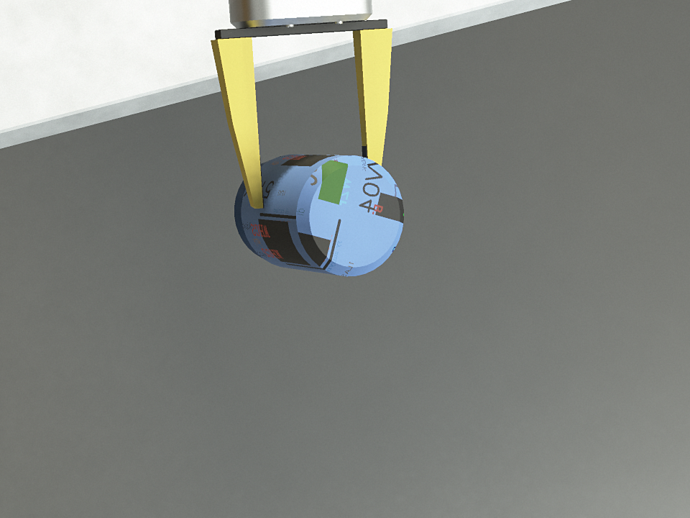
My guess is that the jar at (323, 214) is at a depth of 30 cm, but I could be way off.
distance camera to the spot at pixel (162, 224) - 259.2 cm
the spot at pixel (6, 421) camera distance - 247.5 cm
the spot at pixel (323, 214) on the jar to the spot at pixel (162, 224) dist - 144.1 cm
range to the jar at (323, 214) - 116.9 cm
